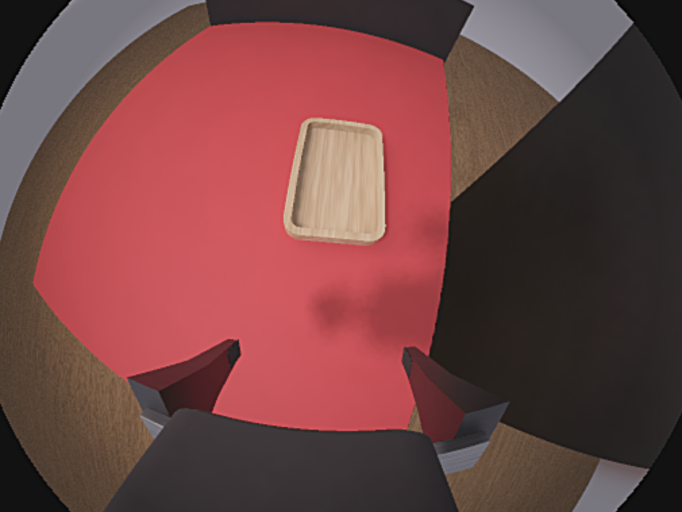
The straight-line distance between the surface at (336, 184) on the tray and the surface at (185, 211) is 185 mm.
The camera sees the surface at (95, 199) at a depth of 214 mm.
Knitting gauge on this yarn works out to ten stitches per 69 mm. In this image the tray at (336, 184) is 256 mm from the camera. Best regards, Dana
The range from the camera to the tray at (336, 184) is 256 mm.
